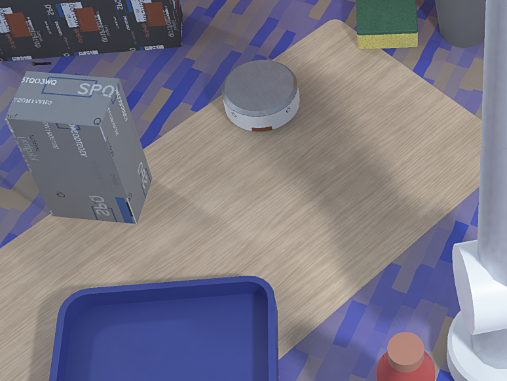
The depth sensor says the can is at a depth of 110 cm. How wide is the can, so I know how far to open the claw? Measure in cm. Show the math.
Depth = 110.0 cm (your figure)
Endpoints: (224, 103), (297, 88)
Size in the image = √((297 − 224)² + (103 − 88)²) = 75 px
Focal length ≈ 1020 px
Real size = depth × size in the image / focal length = 110.0 × 75 / 1020 = 8.1 cm
